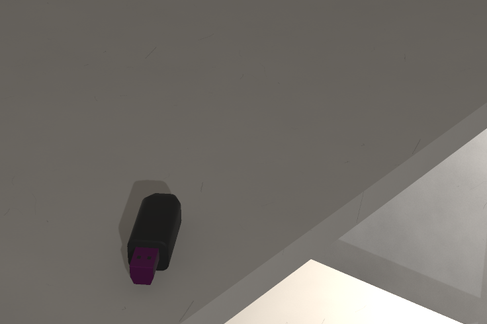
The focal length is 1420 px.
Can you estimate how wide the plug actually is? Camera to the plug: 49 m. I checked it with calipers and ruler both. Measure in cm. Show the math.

49 m can't be right, so I'll go by the picture.
Depth ≈ 48.8 cm
Endpoints: (131, 232), (174, 245)
Size in the image = sqrt((174 - 131)^2 + (245 - 232)^2) = 45 px
Actual size = depth * size in the image / focal length = 48.8 * 45 / 1420 = 1.5 cm
